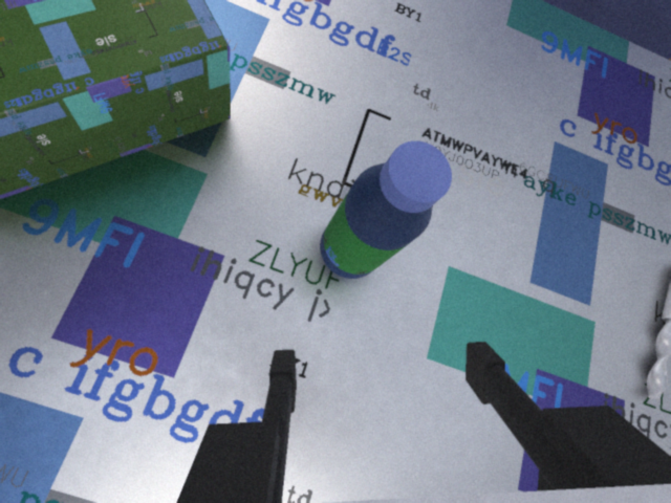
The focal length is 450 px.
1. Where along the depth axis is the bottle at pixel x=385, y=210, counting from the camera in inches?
8.4 in.
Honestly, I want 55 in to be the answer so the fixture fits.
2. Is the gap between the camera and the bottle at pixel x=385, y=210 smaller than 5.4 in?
Nope.
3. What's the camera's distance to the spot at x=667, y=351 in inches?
13.4 in.
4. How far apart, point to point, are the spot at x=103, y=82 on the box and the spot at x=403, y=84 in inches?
8.9 in.
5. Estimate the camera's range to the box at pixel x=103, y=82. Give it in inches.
9.1 in.
